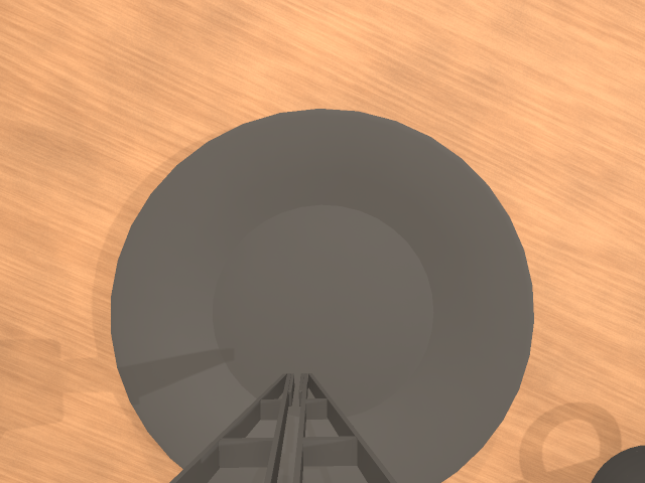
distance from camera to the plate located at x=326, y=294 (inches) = 8.1
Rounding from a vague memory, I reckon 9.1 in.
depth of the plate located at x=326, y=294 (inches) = 8.1
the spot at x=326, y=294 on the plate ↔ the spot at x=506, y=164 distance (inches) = 4.6
